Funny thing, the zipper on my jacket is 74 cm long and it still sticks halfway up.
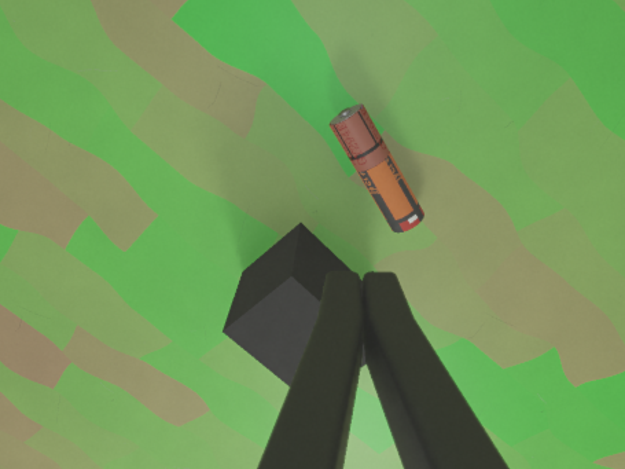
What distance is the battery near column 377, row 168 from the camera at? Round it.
18 cm
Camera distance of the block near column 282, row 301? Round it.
18 cm
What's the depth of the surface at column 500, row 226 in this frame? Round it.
21 cm
